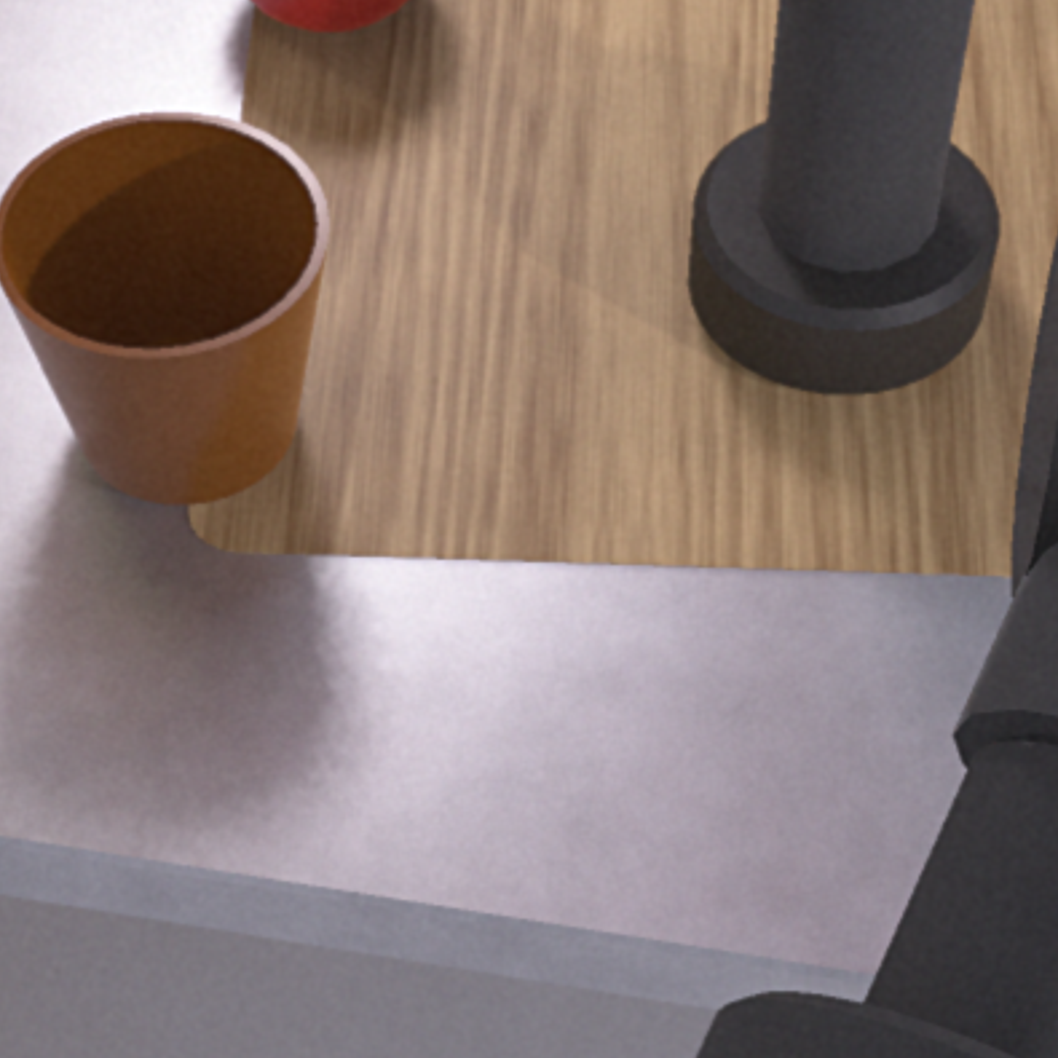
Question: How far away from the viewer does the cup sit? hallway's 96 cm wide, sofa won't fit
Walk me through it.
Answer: True size ≈ 8.6 cm
Endpoints: (42, 369), (327, 226)
Size in pixels = √((327 − 42)² + (369 − 226)²) = 319 px
Focal length ≈ 2830 px
Depth = focal length × true size ÷ size in pixels = 2830 × 8.6 ÷ 319 = 76.3 cm
